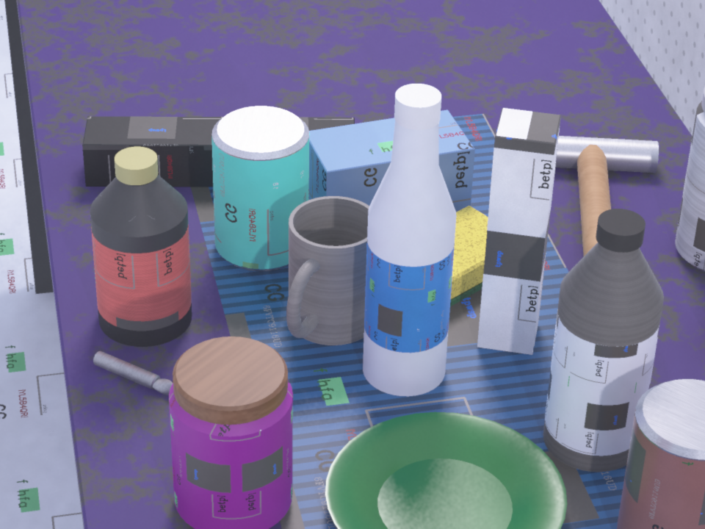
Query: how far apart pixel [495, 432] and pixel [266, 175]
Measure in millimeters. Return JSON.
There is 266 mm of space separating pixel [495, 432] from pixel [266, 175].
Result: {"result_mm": 266}
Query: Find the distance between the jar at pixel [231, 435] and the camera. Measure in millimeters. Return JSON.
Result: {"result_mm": 1074}
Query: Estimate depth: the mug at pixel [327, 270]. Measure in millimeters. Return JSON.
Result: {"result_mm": 1254}
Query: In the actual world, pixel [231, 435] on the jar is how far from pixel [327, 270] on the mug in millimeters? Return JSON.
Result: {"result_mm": 214}
